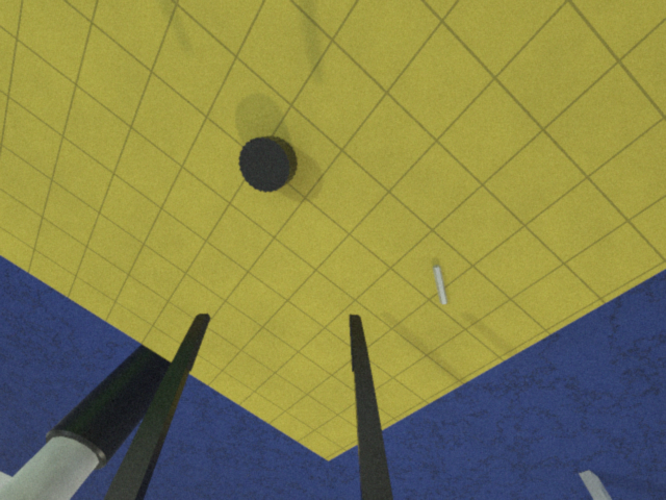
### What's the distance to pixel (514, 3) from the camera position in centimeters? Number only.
13.9

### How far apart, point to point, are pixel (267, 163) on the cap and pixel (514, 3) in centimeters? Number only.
15.6

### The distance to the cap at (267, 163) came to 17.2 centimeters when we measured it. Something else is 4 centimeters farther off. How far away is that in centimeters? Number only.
21.2

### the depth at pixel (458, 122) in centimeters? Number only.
16.5

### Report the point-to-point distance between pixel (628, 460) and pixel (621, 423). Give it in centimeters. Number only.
30.7

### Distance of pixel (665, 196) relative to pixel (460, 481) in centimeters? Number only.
218.6

